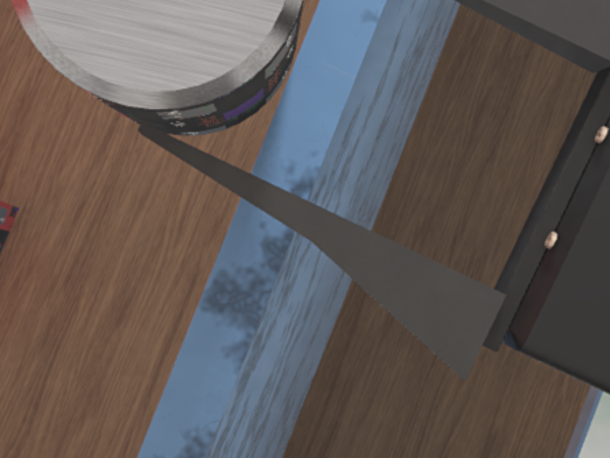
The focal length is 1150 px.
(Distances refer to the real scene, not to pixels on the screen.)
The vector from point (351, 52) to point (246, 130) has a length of 99.5cm.
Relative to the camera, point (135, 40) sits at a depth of 28.4cm.
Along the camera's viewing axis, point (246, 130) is 136.3cm out.
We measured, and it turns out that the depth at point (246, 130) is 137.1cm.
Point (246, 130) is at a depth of 137.1cm.
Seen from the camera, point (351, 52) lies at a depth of 37.5cm.
